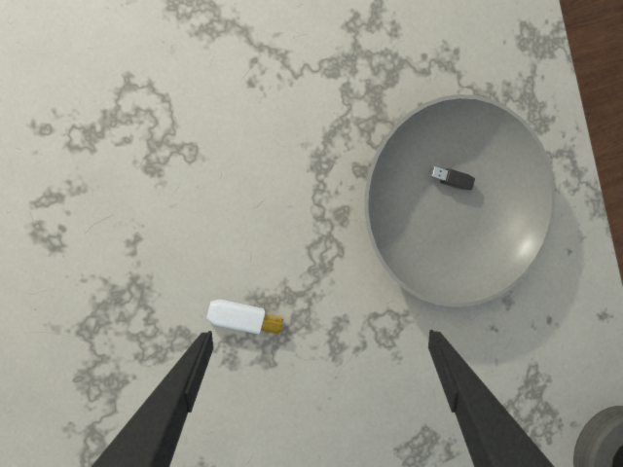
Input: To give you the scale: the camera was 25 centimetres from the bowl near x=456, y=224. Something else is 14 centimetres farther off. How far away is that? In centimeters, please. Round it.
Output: That would be 39 centimetres.
